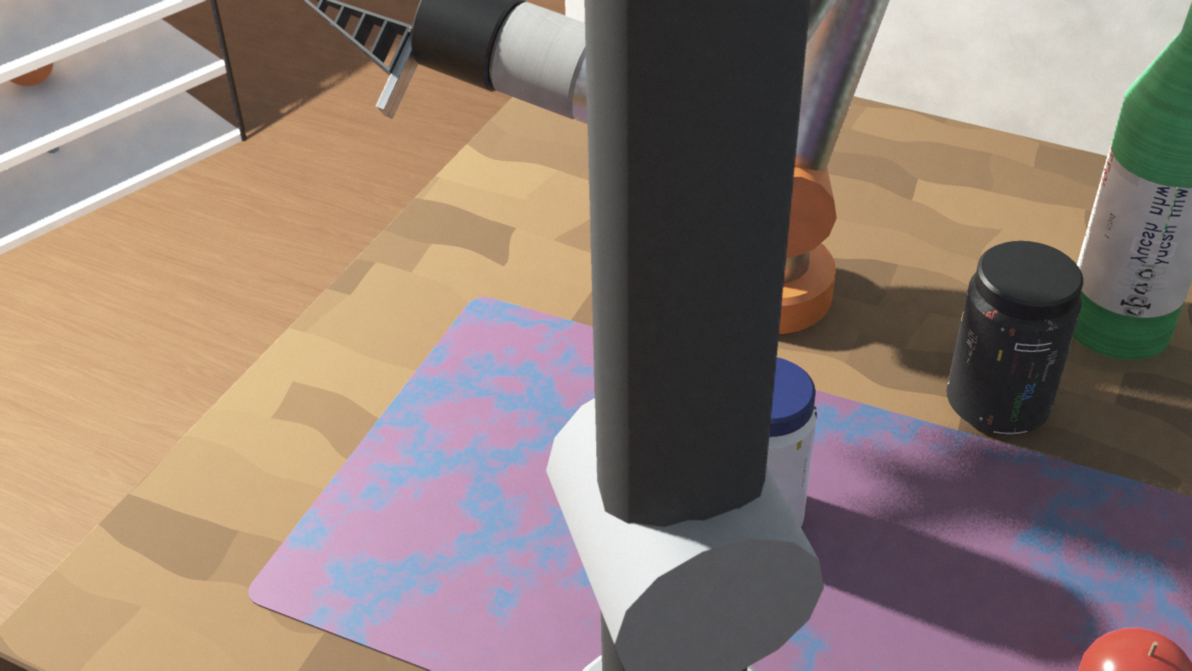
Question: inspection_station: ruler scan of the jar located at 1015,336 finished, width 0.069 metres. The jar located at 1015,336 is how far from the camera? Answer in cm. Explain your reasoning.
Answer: Real span = 6.9 cm (from the question)
Opposite edges: (960, 321), (1067, 352)
Span in pixels = √((1067 - 960)² + (352 - 321)²) = 111 px
Focal length ≈ 1390 px
Depth = focal length × real span / span in pixels = 1390 × 6.9 / 111 = 86.4 cm
